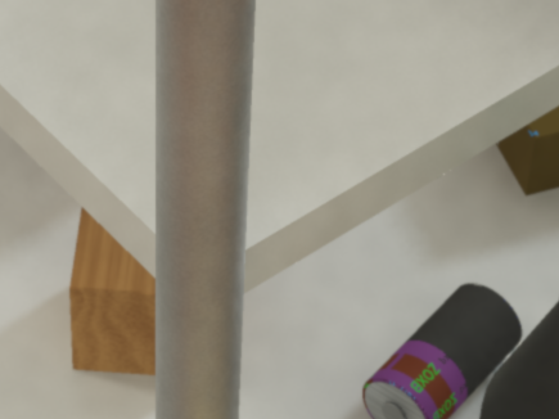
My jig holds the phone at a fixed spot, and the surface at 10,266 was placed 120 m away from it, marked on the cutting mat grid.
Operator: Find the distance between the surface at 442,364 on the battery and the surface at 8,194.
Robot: 0.167 m
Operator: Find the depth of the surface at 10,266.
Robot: I think there's been a mix-up: it looks like 0.832 m, not 120 m.
